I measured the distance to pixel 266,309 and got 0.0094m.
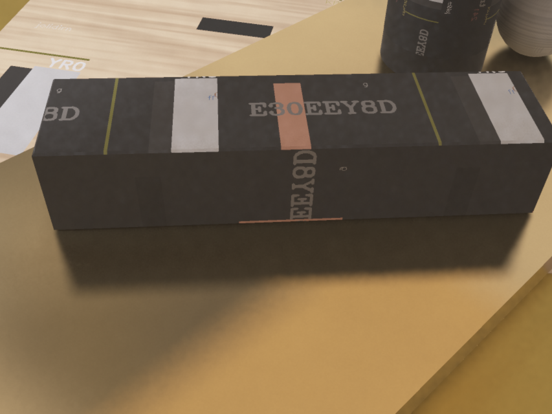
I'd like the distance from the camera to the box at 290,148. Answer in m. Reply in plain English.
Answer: It's about 0.233m away.
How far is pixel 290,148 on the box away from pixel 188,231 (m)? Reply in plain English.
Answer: Looks like 0.053m.
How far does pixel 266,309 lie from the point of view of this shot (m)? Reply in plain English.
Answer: I think there's been a mix-up: it looks like 0.23m, not 0.0094m.
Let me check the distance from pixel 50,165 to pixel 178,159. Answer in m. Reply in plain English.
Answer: Somewhere around 0.044m.
